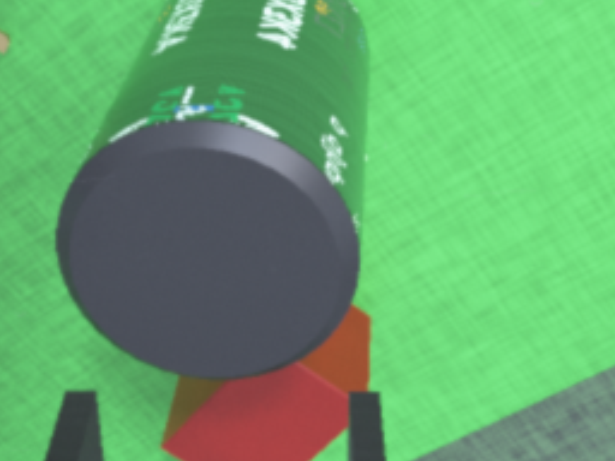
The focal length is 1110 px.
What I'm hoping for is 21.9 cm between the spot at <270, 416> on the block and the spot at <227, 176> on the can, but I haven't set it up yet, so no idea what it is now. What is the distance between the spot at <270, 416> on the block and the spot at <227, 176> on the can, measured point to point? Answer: About 14.2 cm.
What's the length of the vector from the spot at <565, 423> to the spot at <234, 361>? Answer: About 104.8 cm.
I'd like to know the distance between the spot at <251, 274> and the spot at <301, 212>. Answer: About 1.9 cm.
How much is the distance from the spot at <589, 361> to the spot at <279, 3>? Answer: About 18.3 cm.
